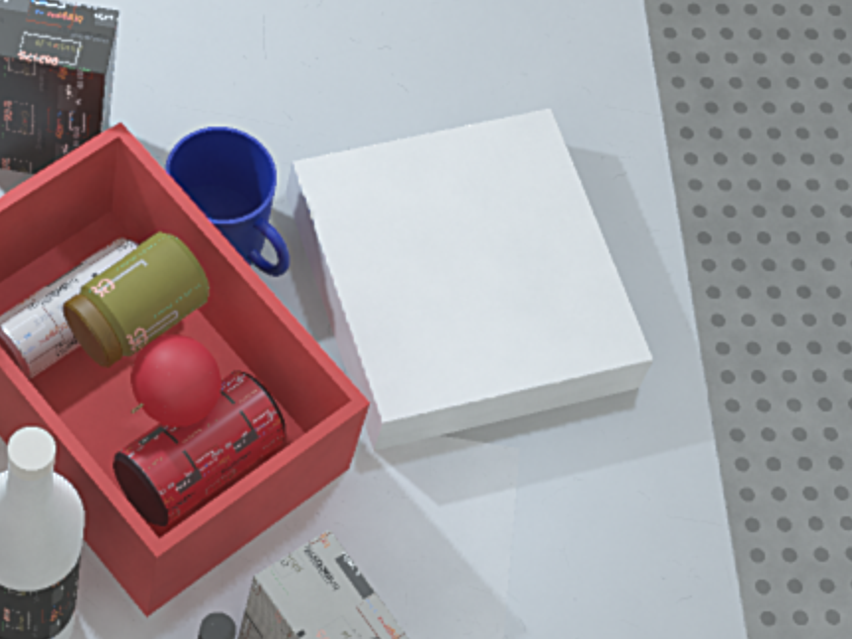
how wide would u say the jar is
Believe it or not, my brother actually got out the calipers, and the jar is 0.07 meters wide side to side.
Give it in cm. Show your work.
Real size ≈ 7.0 cm, as given
There's nothing to calculate: the width is 7.0 cm.
